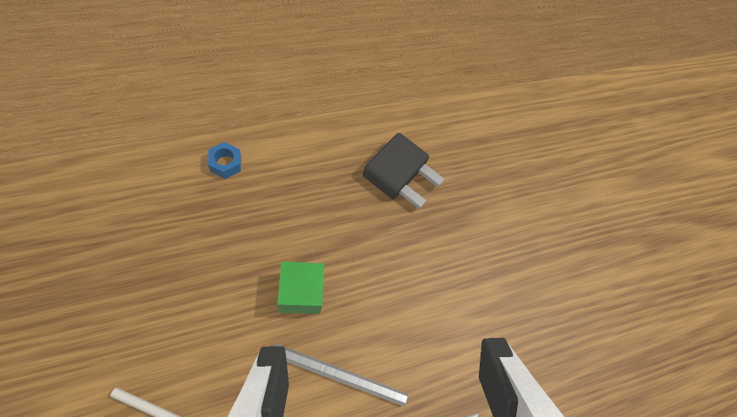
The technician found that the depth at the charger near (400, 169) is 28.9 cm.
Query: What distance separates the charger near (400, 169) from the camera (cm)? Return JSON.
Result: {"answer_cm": 28.9}
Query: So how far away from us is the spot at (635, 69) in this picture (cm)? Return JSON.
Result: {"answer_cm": 38.9}
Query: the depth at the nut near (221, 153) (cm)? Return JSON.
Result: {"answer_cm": 28.7}
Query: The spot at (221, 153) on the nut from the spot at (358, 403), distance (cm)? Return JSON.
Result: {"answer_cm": 17.6}
